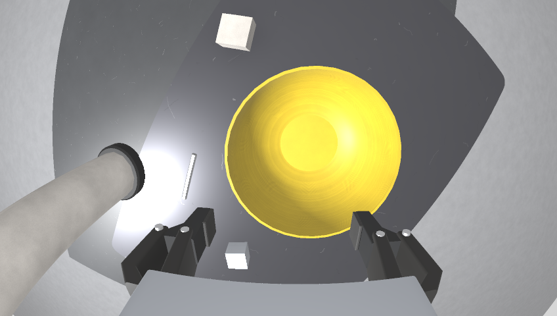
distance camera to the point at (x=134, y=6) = 0.28 meters
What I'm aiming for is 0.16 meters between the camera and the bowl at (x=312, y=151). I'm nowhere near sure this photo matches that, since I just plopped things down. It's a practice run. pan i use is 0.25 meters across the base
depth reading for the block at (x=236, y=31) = 0.26 meters
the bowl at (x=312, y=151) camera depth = 0.33 meters
